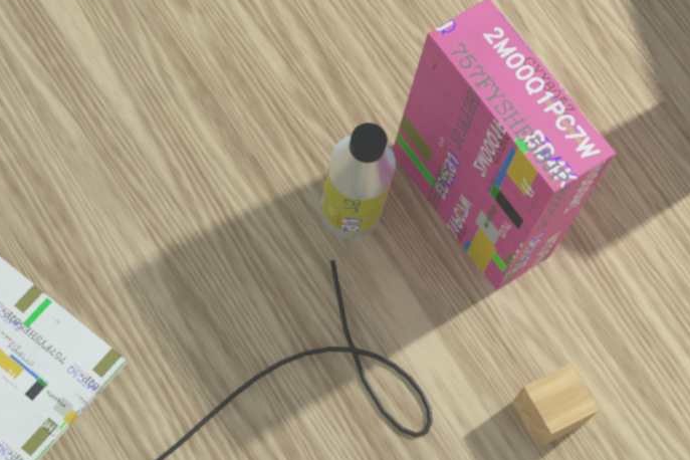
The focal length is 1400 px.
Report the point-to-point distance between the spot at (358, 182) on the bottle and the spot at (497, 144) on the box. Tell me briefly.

I'd say 12.6cm.

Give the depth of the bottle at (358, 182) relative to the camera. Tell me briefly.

Maybe 116.1cm.

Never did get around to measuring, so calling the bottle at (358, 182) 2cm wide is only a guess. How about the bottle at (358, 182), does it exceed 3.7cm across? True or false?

true

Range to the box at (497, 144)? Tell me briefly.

About 108.7cm.

